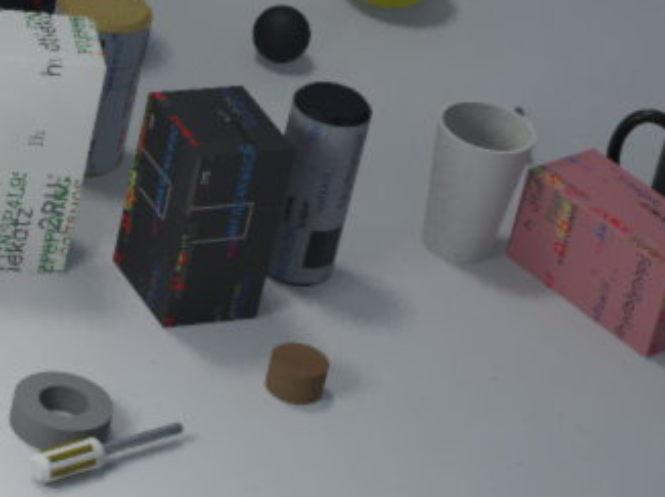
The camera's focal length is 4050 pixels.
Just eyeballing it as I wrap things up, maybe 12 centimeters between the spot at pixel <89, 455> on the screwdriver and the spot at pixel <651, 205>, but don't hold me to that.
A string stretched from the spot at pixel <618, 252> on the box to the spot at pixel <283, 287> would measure 23 centimeters.
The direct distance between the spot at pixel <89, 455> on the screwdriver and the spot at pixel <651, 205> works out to 49 centimeters.
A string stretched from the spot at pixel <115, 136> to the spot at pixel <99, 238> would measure 9 centimeters.
